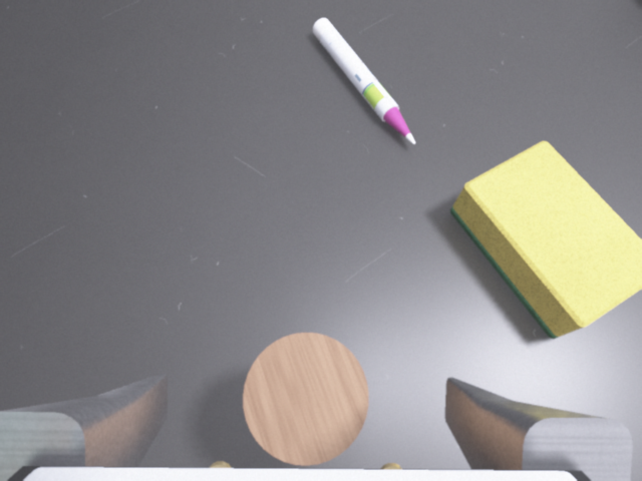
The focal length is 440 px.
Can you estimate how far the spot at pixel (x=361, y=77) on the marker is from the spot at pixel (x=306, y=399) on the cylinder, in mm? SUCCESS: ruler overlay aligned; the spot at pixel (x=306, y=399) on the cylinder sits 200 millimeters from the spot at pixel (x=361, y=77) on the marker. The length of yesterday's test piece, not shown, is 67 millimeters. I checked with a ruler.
200 millimeters
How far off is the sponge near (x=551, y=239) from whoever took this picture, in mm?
about 210 millimeters
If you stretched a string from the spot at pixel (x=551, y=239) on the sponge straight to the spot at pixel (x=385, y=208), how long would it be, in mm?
about 85 millimeters
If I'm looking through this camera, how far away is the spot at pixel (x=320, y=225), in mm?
about 246 millimeters
